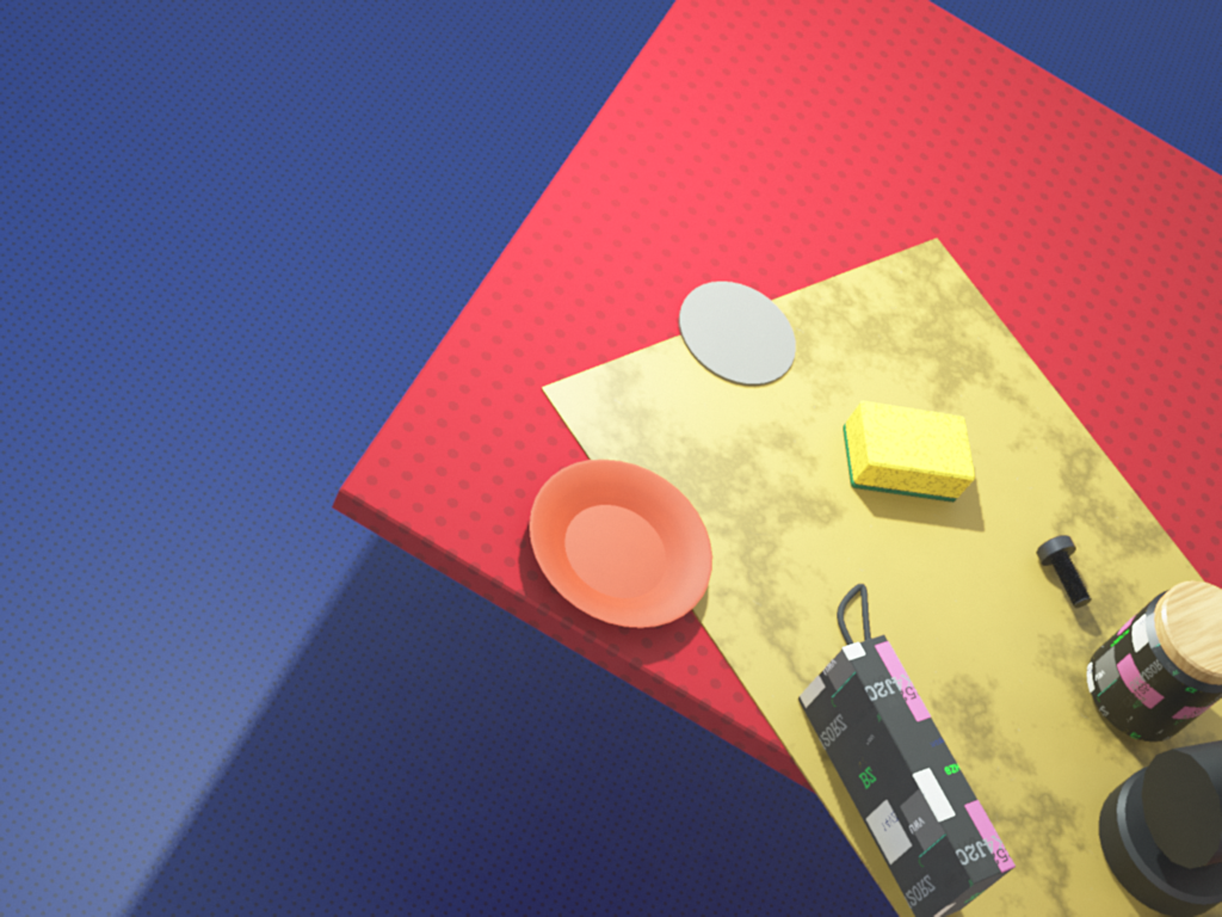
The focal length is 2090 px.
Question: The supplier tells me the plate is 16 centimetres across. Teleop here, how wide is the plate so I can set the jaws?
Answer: 16 centimetres.

